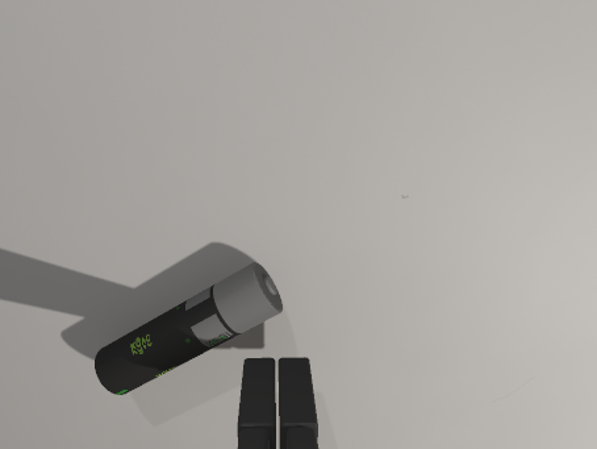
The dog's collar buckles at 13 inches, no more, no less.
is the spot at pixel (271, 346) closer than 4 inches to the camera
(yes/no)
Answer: no
